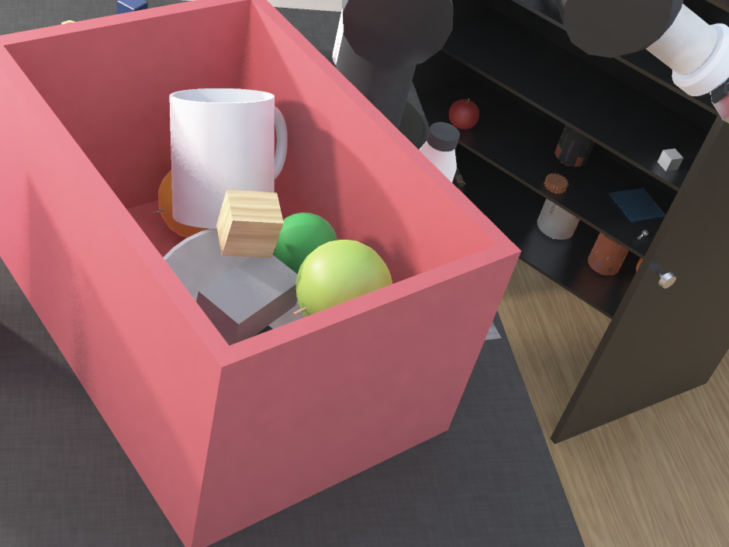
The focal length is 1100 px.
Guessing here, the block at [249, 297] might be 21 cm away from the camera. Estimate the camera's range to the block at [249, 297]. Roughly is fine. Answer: 84 cm
